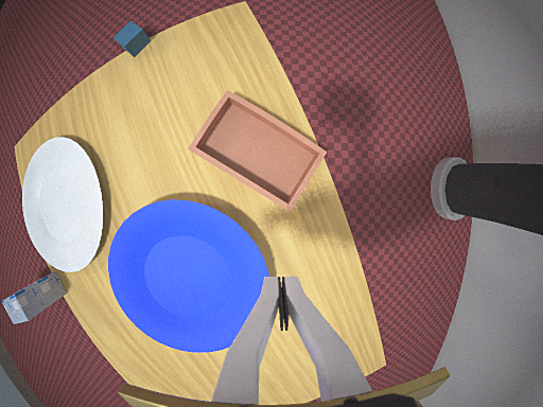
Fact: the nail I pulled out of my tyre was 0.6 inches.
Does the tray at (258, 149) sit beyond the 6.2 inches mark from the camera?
yes
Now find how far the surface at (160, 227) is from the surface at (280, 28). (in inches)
10.6 inches
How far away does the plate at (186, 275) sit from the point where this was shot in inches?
9.1 inches
